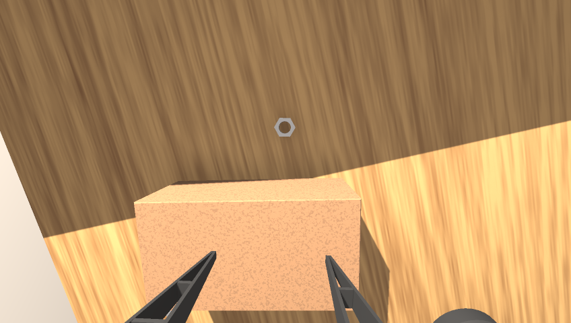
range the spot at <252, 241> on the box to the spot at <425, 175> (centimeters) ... 20
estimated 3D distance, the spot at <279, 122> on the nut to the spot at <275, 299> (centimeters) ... 16
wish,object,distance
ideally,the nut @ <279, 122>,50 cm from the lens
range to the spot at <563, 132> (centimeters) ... 24
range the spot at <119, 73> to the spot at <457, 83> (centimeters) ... 35
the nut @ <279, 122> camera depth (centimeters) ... 24
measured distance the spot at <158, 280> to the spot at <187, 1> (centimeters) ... 27
